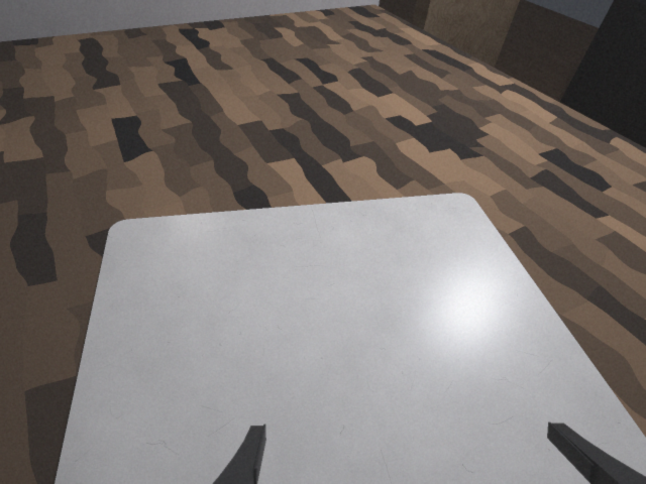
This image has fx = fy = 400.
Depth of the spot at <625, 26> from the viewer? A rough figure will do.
189 cm
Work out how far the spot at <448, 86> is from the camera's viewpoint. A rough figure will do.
71 cm
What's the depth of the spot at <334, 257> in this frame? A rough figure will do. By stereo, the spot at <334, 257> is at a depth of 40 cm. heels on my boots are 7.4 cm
40 cm
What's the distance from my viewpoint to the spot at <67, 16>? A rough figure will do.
71 cm
